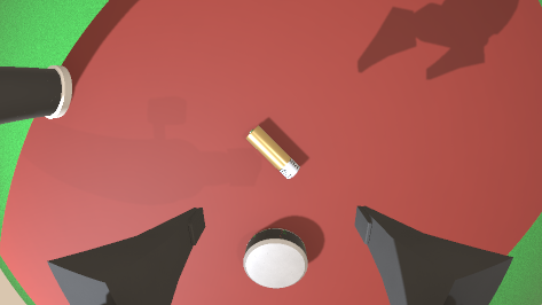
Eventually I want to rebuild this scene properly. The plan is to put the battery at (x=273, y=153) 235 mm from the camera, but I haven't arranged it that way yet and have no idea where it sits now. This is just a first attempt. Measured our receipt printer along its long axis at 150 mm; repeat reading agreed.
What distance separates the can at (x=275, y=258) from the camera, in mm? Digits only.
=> 284
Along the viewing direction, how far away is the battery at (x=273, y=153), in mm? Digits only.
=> 272
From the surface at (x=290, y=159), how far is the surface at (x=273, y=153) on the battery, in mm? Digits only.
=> 22
